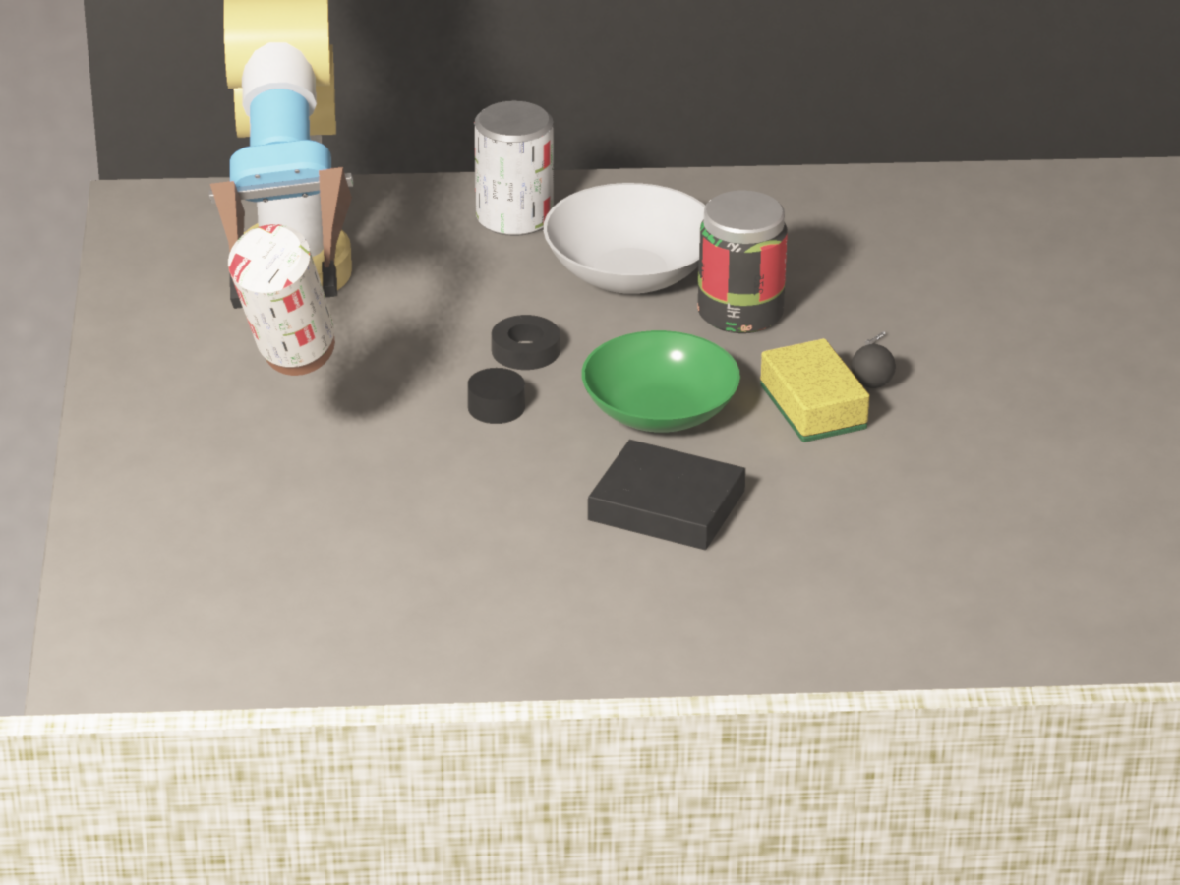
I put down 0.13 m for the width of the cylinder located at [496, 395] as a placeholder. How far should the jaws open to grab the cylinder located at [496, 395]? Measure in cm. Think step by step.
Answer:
Distance ≈ 304.1 cm
Opposite edges: (467, 395), (524, 395)
Span in the image = 524 − 467 = 57 px
Focal length ≈ 3460 px
Real span = distance × span in the image / focal length = 304.1 × 57 / 3460 = 5.0 cm
